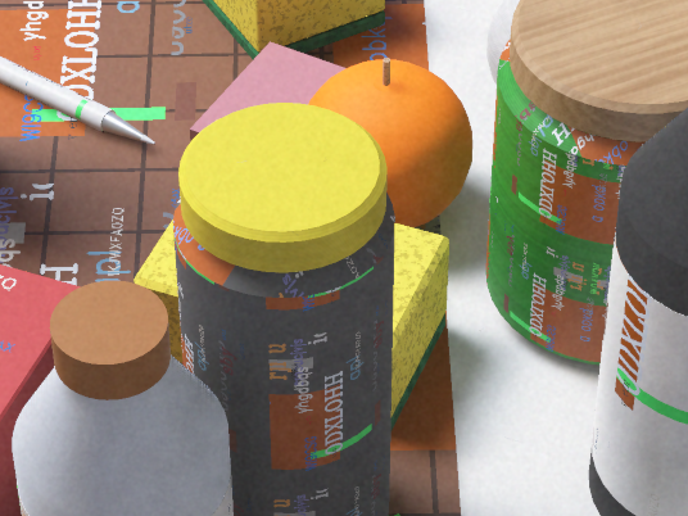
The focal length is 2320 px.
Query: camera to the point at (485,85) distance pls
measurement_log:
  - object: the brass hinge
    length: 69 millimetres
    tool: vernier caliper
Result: 880 millimetres
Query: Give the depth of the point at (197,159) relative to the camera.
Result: 627 millimetres
